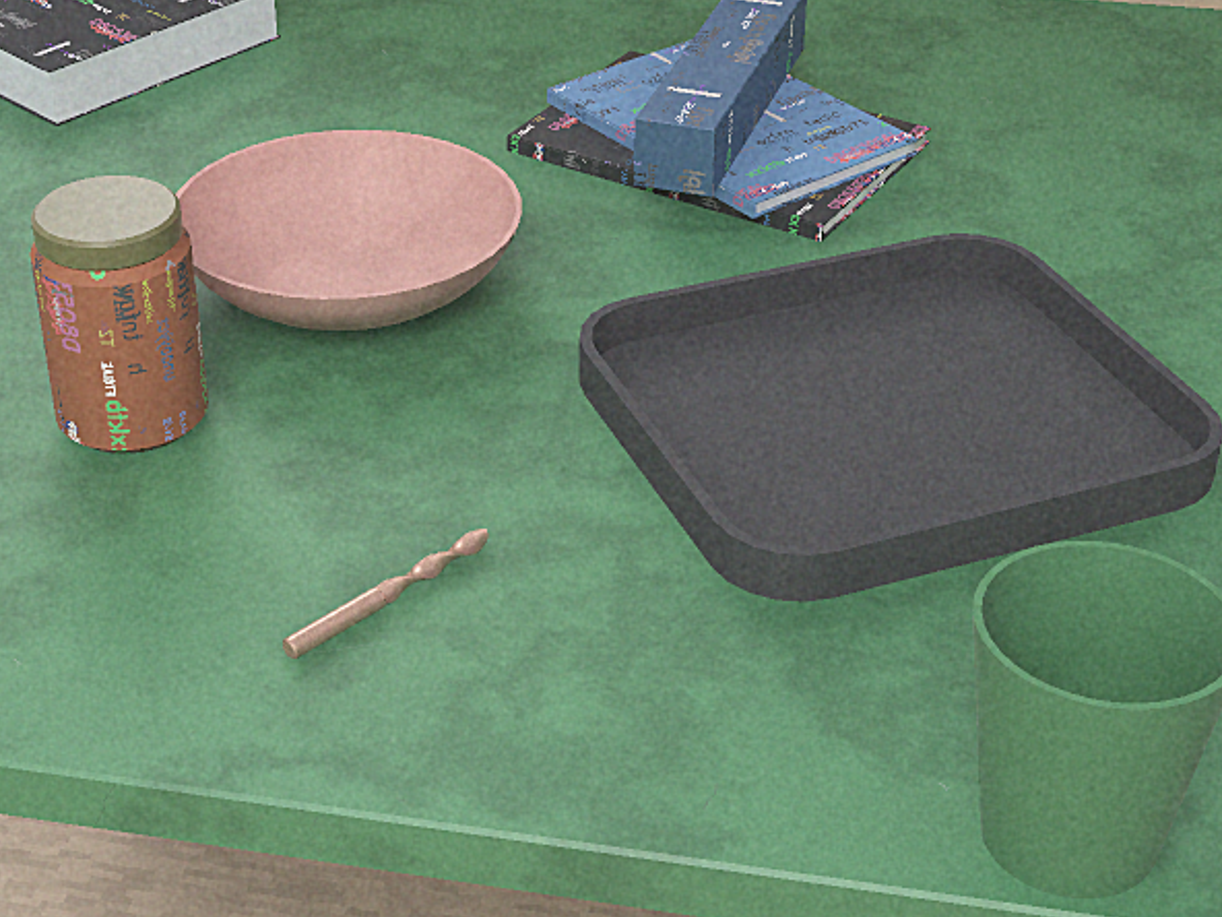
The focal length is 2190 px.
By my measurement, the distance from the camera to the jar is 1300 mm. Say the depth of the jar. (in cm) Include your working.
Depth ≈ 130.0 cm (given)
No estimate is needed, so the answer is 130.0 cm.
